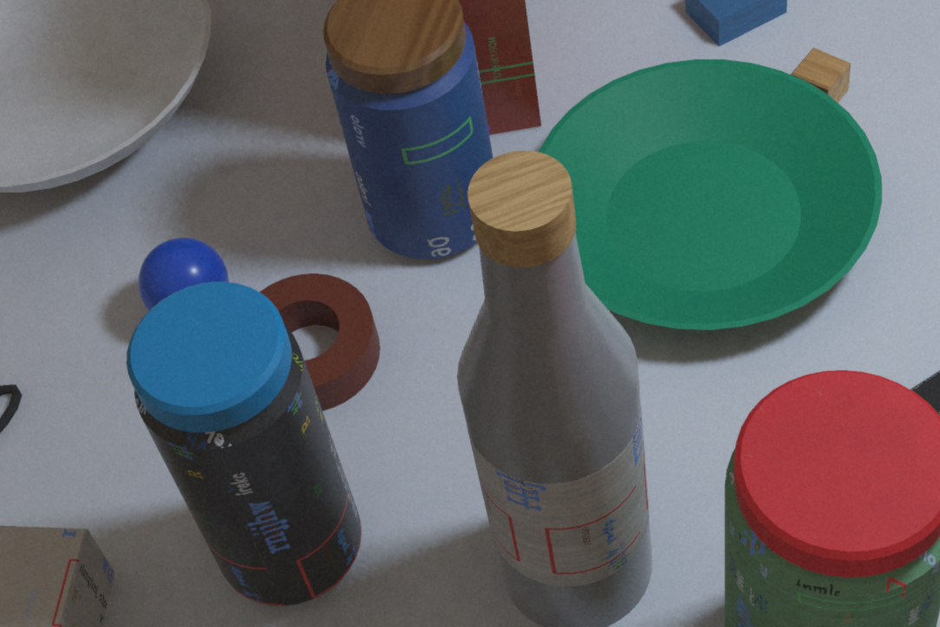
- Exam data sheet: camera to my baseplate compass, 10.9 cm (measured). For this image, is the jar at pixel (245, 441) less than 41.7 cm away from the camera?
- no
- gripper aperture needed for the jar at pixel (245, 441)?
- 5.8 cm
